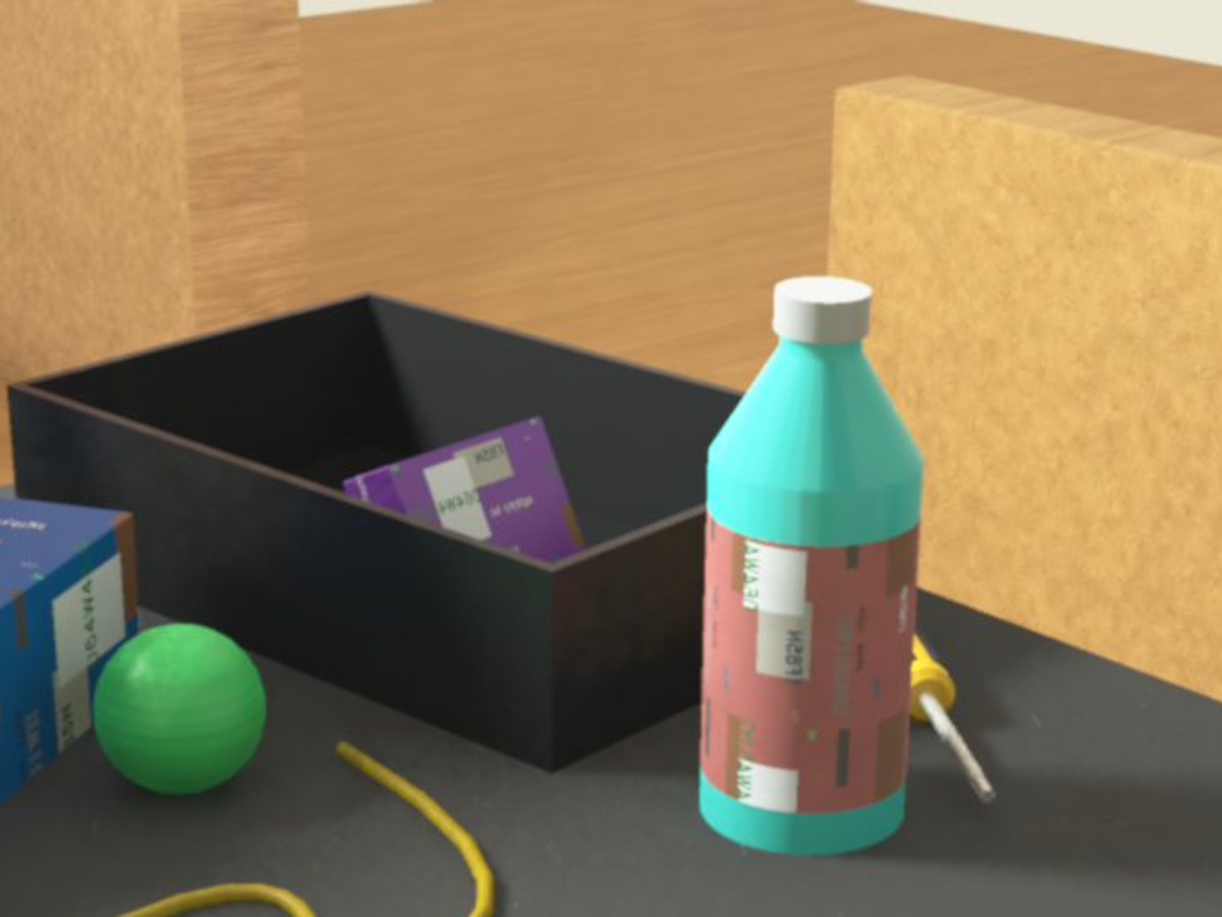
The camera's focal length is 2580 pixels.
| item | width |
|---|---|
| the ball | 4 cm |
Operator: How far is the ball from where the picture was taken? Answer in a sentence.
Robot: It's 61 cm away.
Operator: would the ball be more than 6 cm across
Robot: No.
